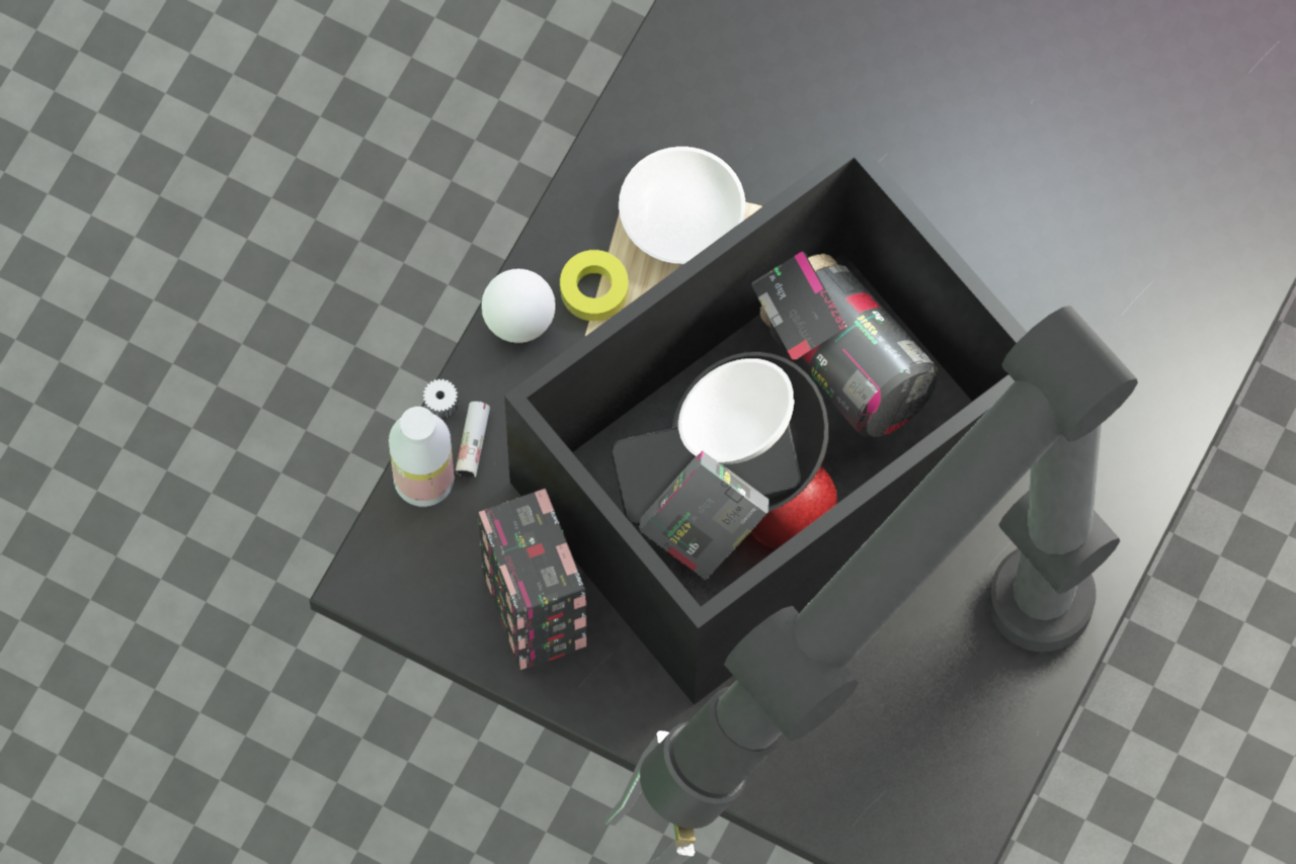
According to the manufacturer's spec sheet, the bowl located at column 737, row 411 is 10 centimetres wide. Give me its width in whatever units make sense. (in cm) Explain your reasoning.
True size = 10.0 cm (as stated)
Answer: 10.0 cm
